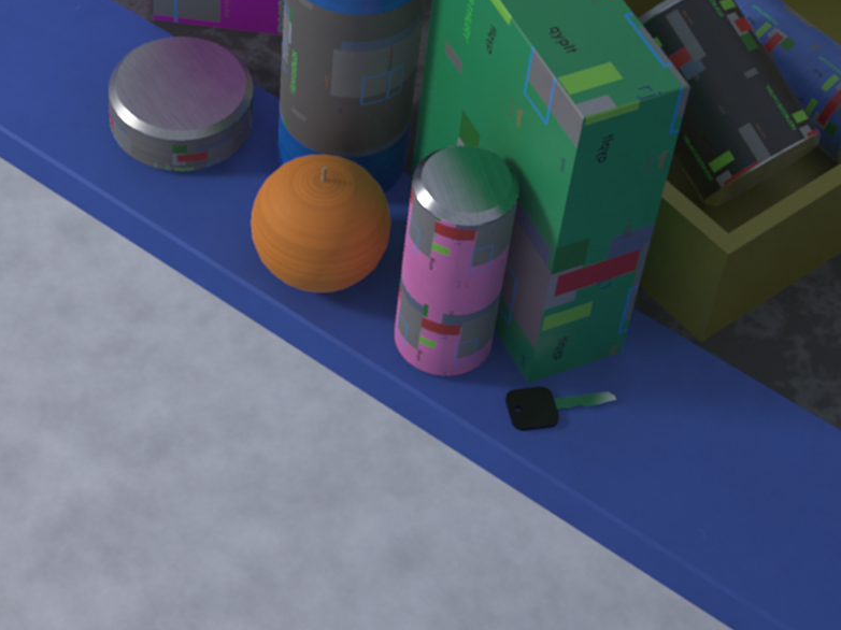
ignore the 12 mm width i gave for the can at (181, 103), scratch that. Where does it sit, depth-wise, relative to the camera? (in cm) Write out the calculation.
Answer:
Real span ≈ 8.3 cm
Endpoints: (109, 104), (252, 104)
Span in the image = 252 - 109 = 143 px
Focal length ≈ 2090 px
Distance from the camera = focal length * real span / span in the image = 2090 * 8.3 / 143 = 121.3 cm
